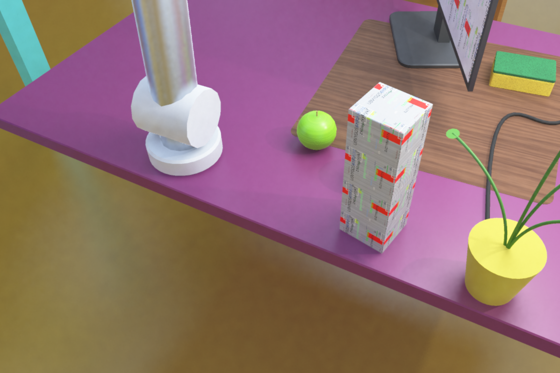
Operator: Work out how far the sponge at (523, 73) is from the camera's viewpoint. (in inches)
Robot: About 38.8 inches
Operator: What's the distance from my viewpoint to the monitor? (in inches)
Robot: About 44.1 inches
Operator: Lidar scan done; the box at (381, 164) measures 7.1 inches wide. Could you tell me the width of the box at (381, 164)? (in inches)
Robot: 7.1 inches
